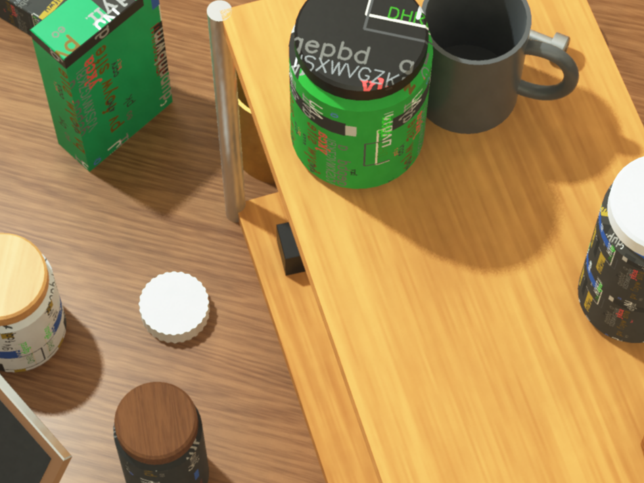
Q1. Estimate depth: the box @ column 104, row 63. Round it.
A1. Around 145 centimetres

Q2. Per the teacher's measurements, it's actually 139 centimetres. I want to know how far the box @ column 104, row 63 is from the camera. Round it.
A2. 139 centimetres

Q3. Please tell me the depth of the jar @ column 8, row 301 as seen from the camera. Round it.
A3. Around 133 centimetres

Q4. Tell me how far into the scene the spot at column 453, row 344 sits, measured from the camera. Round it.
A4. Around 111 centimetres

